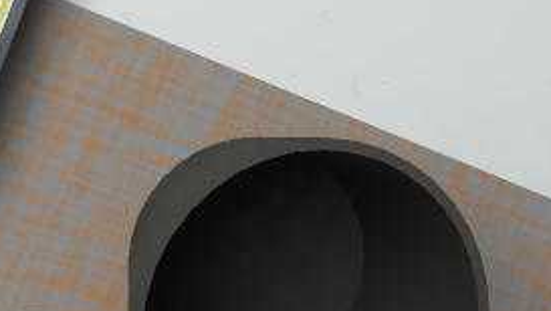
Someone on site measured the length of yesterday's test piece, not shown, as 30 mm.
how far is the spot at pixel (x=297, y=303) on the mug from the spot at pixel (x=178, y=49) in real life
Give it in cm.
10.3
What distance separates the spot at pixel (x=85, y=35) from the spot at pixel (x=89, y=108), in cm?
2.6
